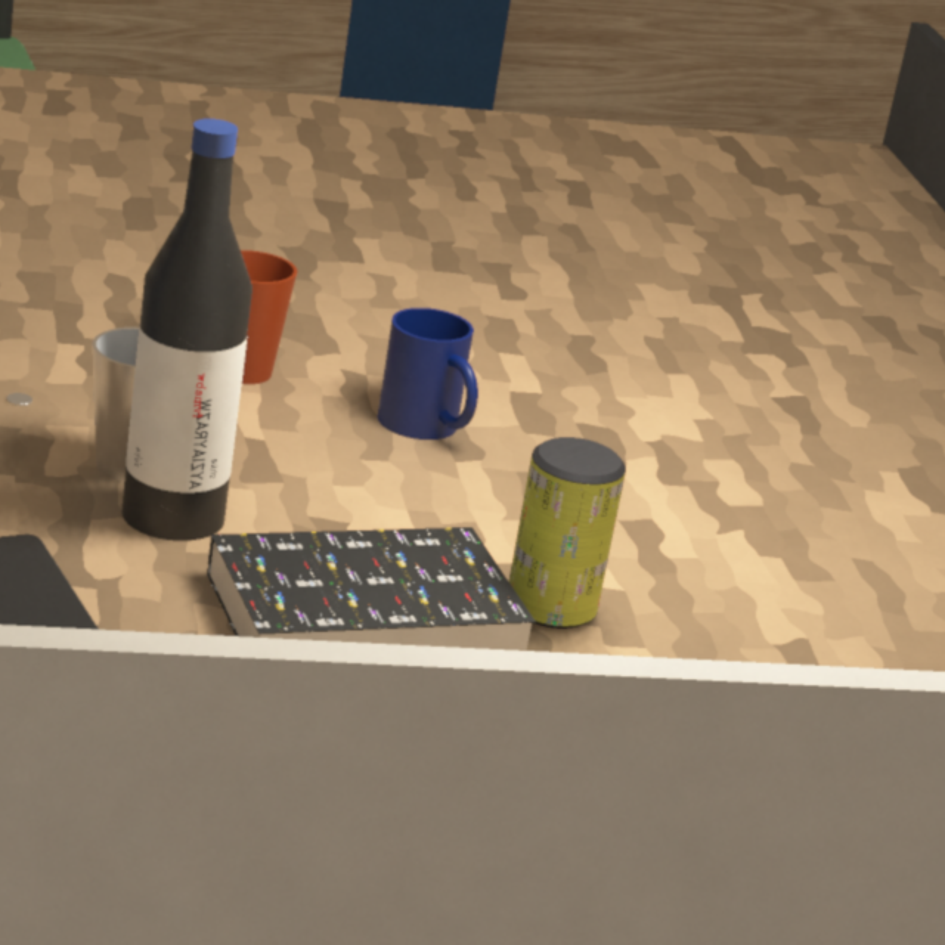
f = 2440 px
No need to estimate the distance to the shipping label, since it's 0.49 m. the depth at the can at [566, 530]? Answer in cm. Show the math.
Real size ~ 13.4 cm
Endpoints: (546, 626), (583, 438)
Size in pixels = sqrt((583 - 546)**2 + (626 - 438)**2) = 192 px
Depth = focal length * real size / size in pixels = 2440 * 13.4 / 192 = 170.3 cm
